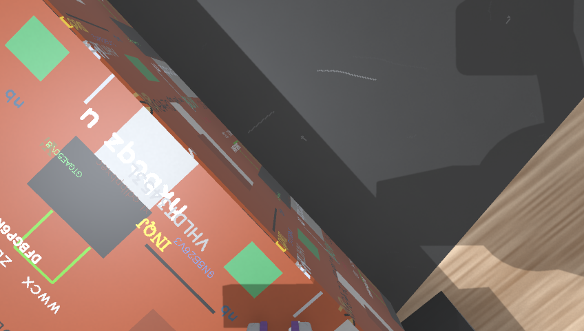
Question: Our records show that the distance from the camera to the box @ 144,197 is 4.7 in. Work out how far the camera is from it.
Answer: 4.7 in

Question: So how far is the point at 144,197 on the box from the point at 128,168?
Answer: approx. 0.4 in

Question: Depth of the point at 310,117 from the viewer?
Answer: approx. 7.8 in

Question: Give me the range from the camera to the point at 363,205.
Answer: approx. 8 in

